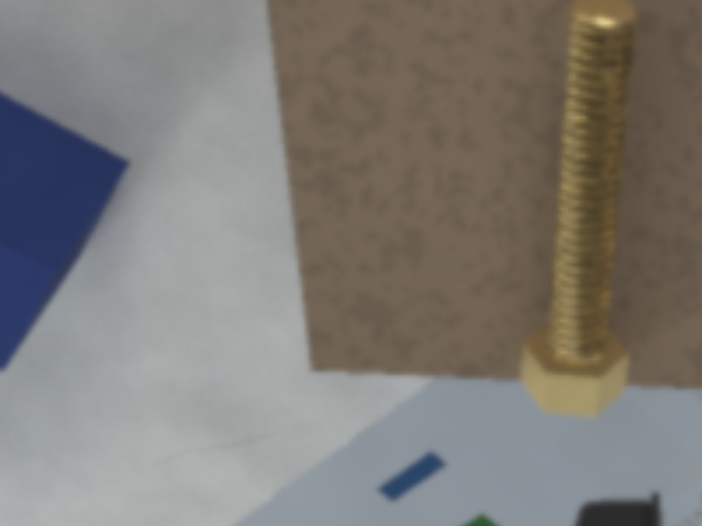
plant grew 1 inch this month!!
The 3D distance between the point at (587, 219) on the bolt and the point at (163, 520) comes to 8.5 inches.
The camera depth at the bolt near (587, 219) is 6.8 inches.
